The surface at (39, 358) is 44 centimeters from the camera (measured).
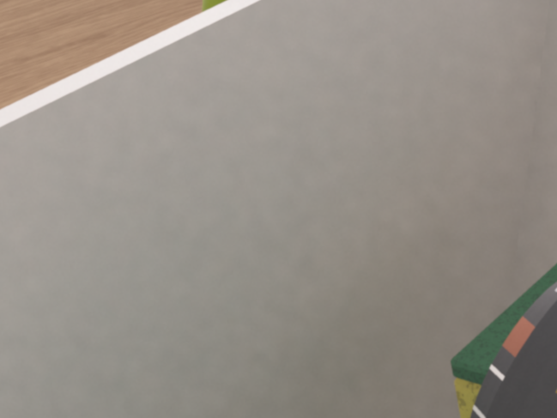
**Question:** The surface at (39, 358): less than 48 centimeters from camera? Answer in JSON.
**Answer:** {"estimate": true}

